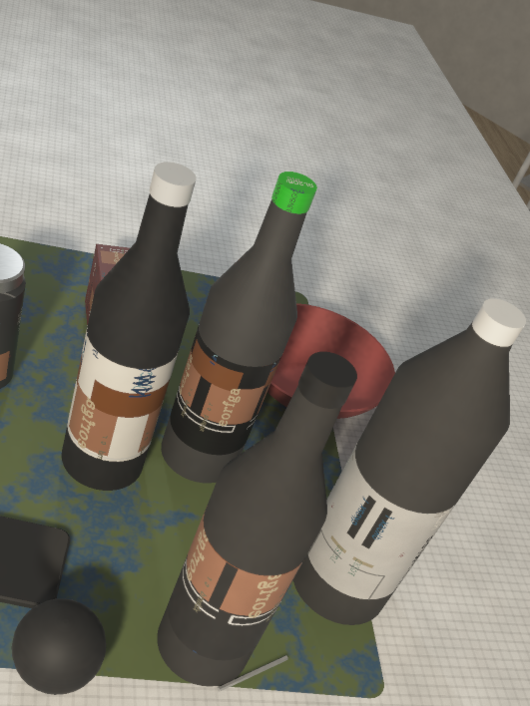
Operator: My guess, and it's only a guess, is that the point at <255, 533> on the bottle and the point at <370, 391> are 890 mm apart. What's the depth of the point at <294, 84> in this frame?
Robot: 1585 mm
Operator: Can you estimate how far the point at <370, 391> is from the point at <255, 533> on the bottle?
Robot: 435 mm
